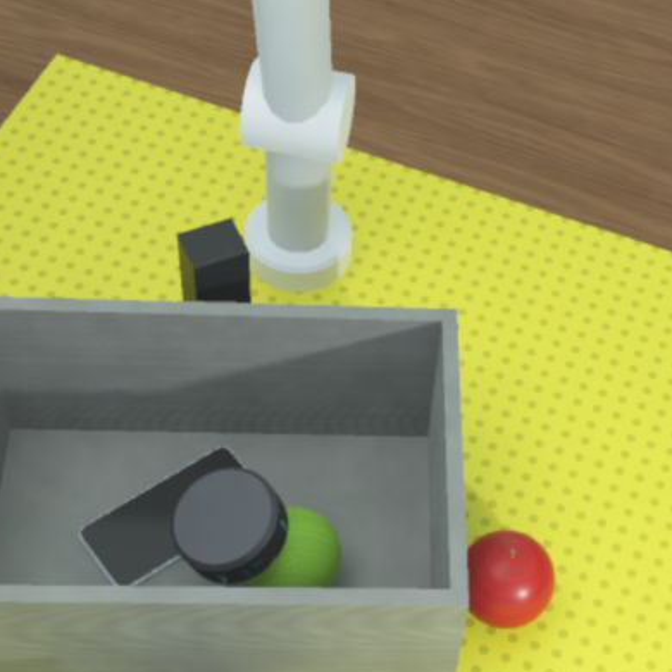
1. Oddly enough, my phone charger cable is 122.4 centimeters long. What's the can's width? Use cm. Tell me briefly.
In reality, the can is 8.8cm wide.
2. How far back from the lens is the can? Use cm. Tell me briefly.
The distance from the camera to the can is 117cm.
